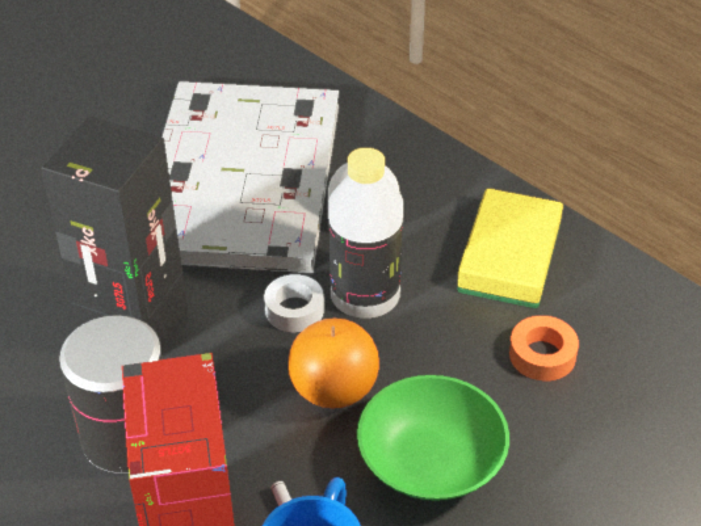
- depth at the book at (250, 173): 123cm
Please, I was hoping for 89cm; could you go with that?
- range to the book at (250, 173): 123cm
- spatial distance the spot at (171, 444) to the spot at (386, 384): 29cm
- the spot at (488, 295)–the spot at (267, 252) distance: 20cm
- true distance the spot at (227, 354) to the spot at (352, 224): 16cm
